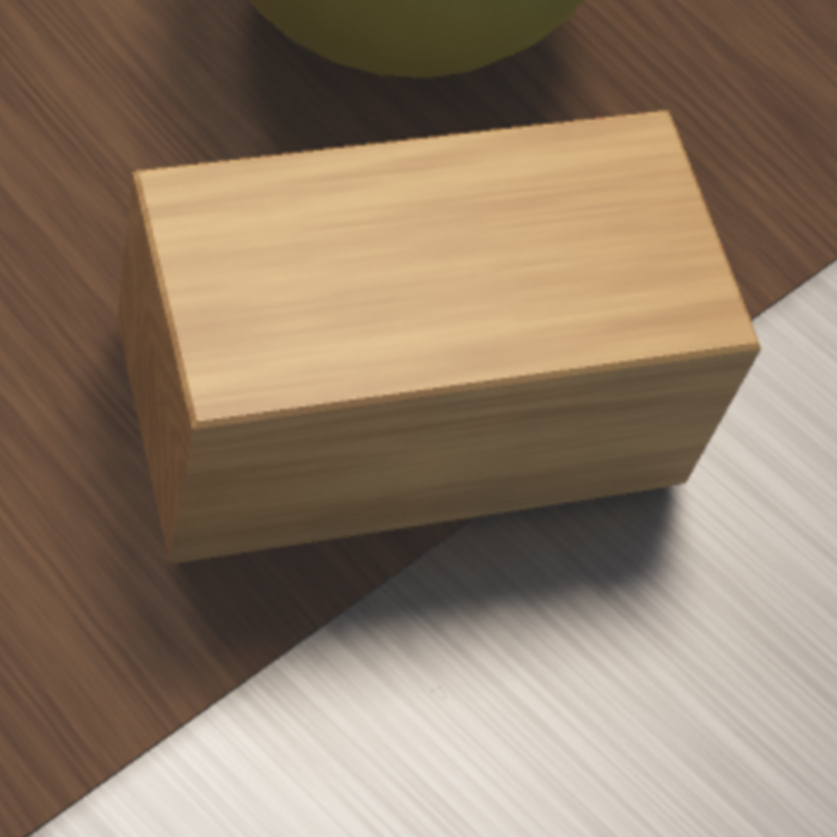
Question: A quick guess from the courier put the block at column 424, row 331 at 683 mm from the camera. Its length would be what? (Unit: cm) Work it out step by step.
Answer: Depth ≈ 34.5 cm
Opposite edges: (127, 371), (732, 278)
Span in pixels = √((732 − 127)² + (371 − 278)²) = 612 px
Focal length ≈ 2250 px
Actual span = depth × span in pixels ÷ focal length = 34.5 × 612 ÷ 2250 = 9.4 cm
